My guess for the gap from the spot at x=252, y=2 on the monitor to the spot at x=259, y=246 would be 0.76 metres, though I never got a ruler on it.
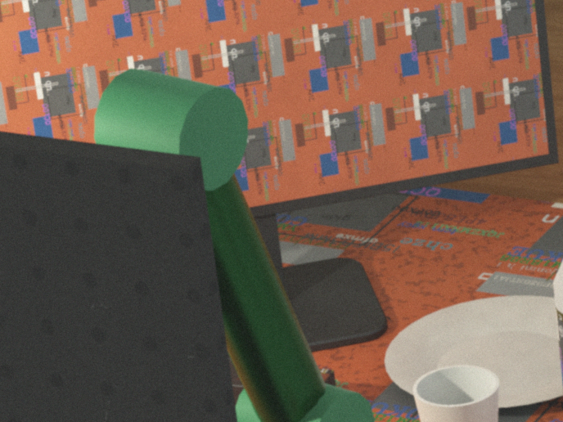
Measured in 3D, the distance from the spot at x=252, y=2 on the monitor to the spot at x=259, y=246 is 0.55 metres.
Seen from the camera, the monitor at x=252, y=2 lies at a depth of 3.1 metres.
